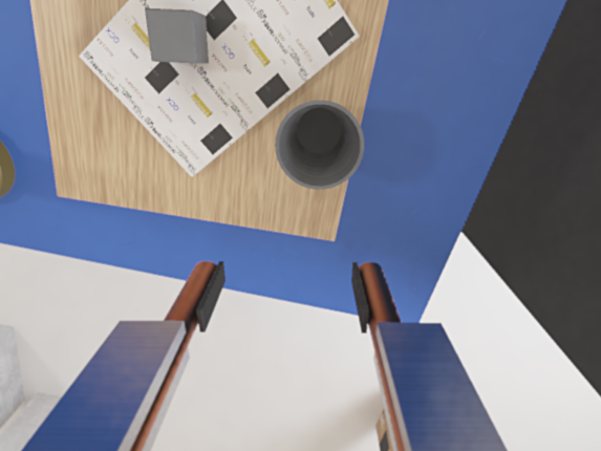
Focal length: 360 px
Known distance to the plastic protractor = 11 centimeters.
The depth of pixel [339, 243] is 40.8 centimeters.
